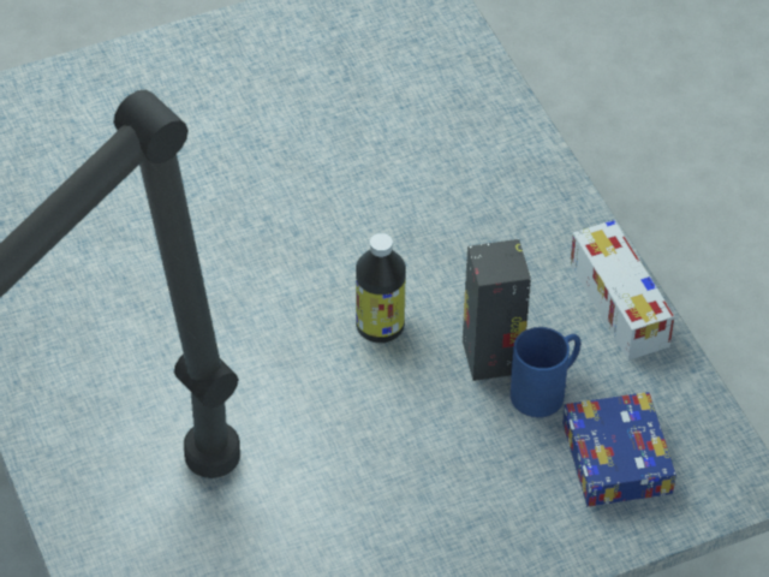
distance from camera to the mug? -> 3.15 metres.
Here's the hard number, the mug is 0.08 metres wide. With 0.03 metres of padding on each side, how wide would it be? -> 0.14 metres.
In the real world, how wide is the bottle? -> 0.07 metres.
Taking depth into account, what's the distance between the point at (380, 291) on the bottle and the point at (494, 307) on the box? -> 0.18 metres.
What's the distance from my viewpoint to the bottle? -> 3.43 metres.
